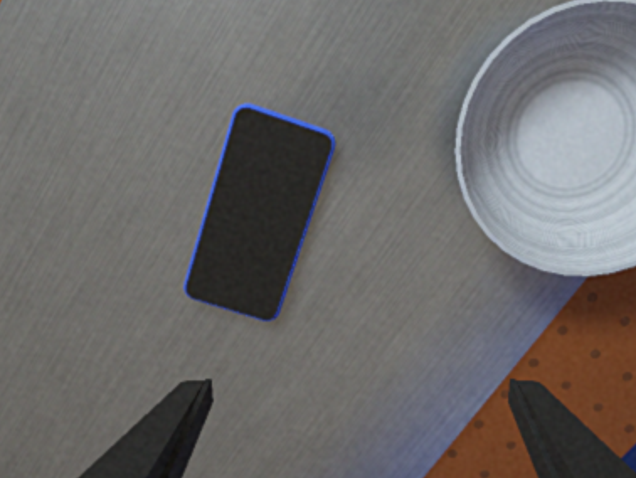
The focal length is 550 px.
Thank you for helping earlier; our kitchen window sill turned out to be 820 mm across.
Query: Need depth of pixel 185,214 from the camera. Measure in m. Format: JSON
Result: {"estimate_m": 0.402}
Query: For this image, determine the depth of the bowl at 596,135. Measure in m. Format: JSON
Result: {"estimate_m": 0.359}
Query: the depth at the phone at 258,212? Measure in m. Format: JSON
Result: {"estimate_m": 0.389}
